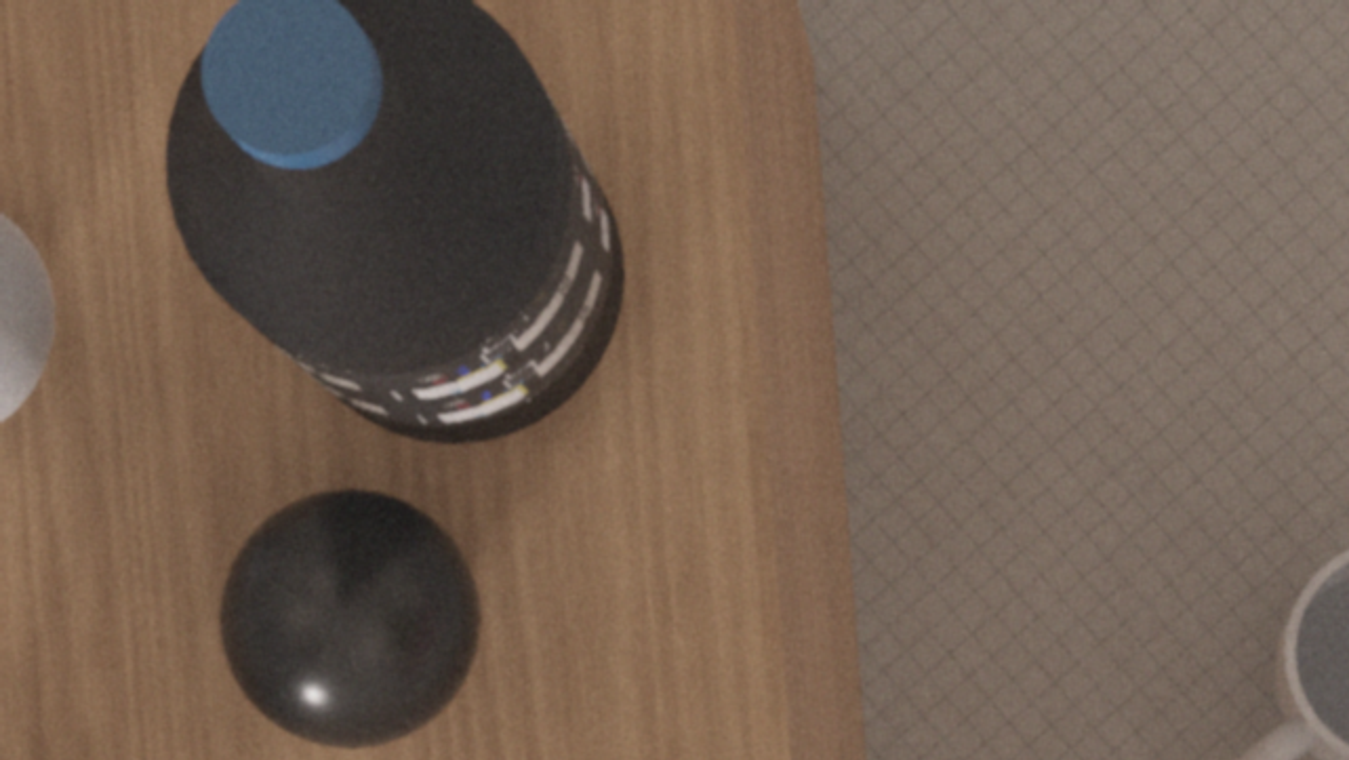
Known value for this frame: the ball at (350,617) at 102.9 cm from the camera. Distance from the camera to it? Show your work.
Distance from the camera = 102.9 cm (from the question)
Answer: 102.9 cm
